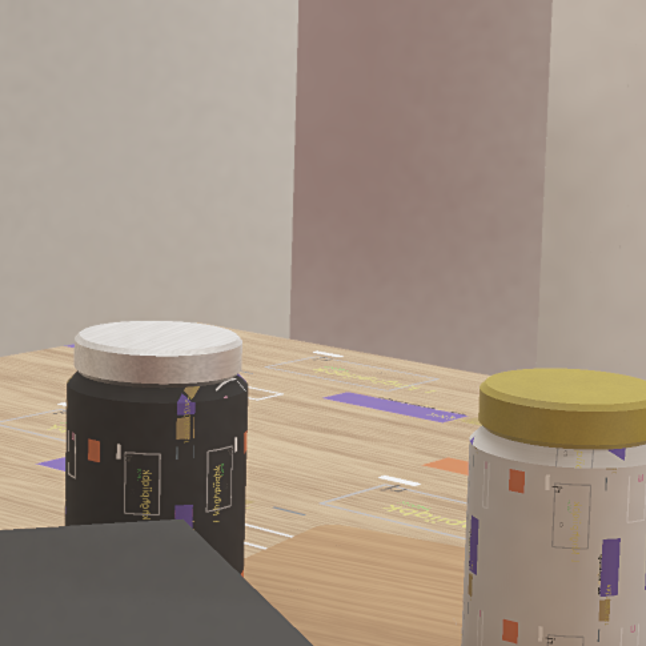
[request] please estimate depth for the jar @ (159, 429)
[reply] ~82.4 cm.
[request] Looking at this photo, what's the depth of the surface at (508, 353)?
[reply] ~265.3 cm.
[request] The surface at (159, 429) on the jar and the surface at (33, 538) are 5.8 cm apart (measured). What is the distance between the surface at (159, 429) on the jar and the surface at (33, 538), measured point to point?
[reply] 5.8 cm.
